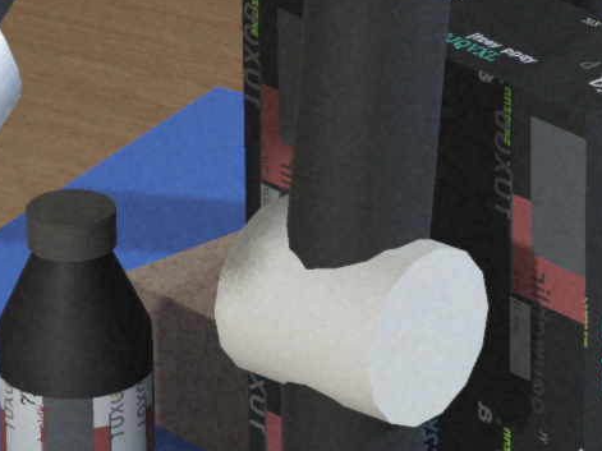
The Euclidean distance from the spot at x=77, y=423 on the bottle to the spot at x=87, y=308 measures 0.04 m.
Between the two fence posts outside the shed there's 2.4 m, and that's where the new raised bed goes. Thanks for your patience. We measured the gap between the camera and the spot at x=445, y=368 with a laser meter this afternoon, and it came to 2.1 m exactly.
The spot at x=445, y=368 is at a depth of 2.1 m.
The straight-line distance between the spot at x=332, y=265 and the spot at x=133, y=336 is 0.16 m.
